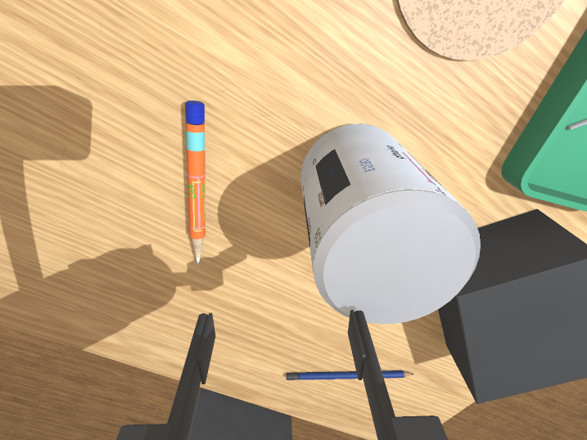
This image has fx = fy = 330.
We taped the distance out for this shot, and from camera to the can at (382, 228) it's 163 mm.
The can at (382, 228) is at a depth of 163 mm.
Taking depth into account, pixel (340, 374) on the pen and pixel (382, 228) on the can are 327 mm apart.
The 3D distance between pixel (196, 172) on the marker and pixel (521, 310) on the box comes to 294 mm.
